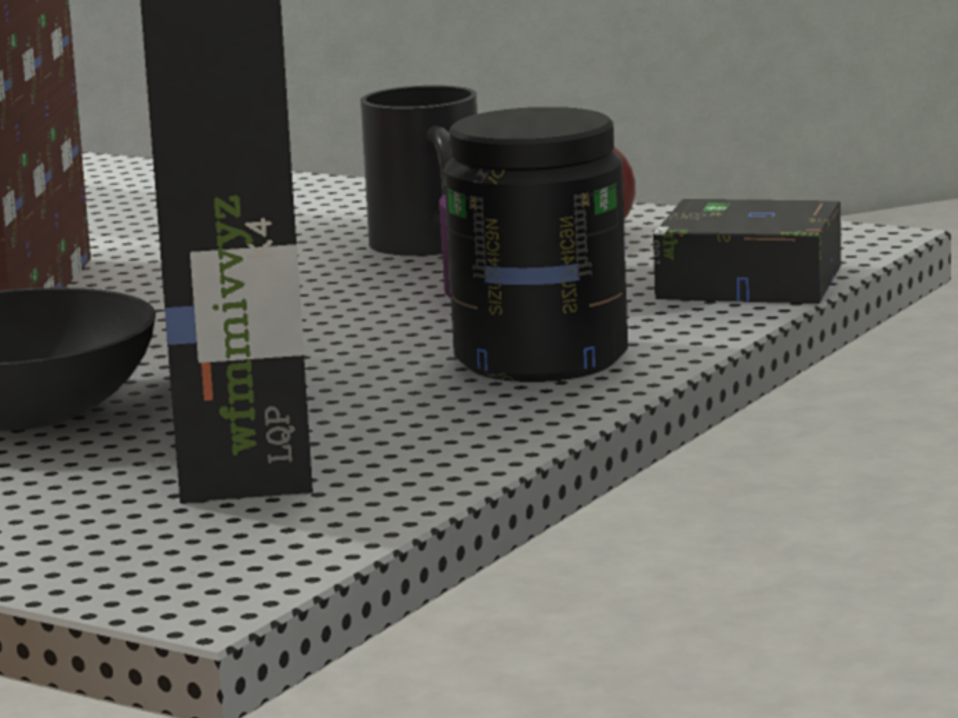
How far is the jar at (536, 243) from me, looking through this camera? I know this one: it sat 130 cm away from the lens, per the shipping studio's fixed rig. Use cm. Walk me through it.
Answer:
Distance ~ 130.0 cm, as given
There's nothing to calculate: the depth is 130.0 cm.
